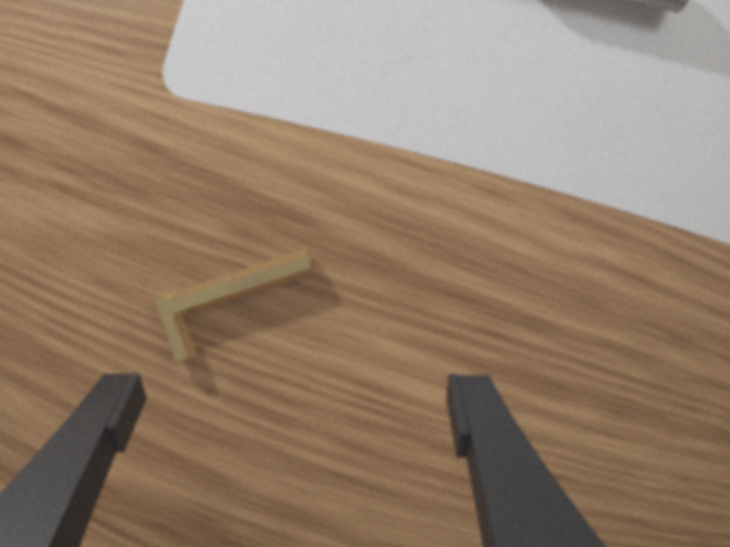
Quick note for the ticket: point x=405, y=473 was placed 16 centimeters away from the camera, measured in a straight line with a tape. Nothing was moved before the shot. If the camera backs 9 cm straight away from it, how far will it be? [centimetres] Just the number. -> 25
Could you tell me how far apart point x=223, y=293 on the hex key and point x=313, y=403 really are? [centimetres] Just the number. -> 4
